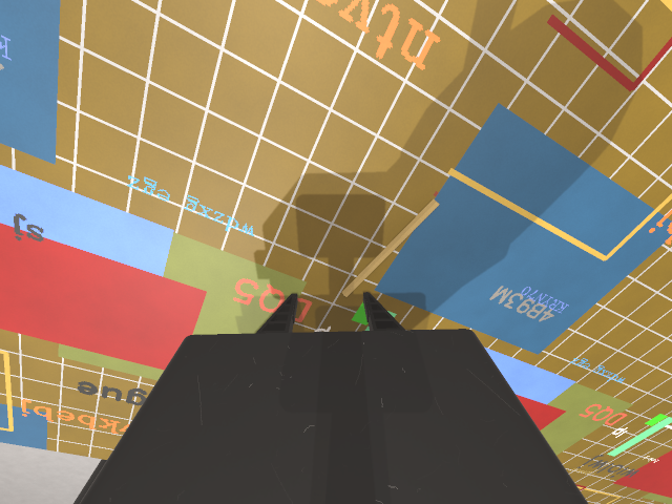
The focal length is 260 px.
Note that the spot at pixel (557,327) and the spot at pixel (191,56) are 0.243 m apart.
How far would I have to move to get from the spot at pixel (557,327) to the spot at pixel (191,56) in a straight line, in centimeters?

24.3 centimetres

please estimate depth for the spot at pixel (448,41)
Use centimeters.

about 10 centimetres

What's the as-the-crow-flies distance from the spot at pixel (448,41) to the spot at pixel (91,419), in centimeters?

about 31.1 centimetres

